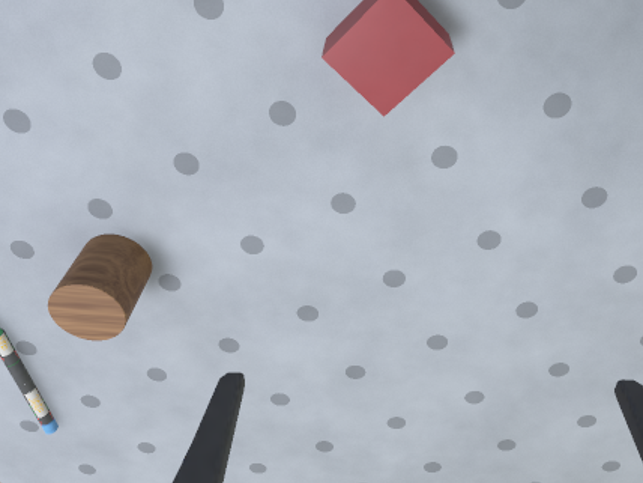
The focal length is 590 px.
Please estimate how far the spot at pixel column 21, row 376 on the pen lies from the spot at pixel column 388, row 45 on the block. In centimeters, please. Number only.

32.7

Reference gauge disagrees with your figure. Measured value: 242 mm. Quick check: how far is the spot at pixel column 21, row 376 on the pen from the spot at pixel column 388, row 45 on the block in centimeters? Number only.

24.2

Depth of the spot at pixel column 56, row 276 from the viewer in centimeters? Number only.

26.7

